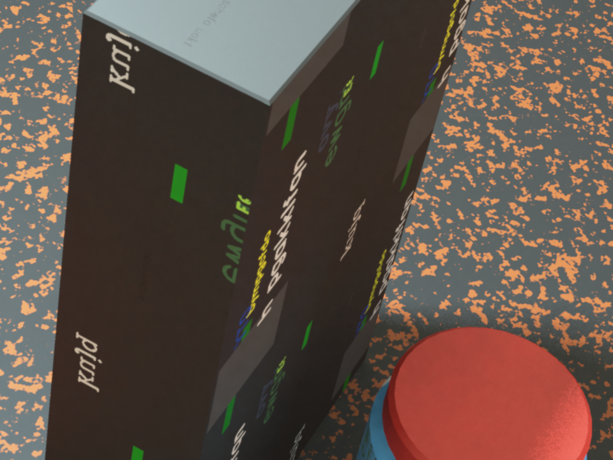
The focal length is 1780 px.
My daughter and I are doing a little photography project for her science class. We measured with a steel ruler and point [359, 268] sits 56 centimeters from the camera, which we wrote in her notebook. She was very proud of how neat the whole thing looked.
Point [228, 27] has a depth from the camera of 39.4 centimeters.
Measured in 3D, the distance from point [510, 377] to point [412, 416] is 3.5 centimeters.
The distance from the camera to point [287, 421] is 56.9 centimeters.
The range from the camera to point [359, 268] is 56 centimeters.
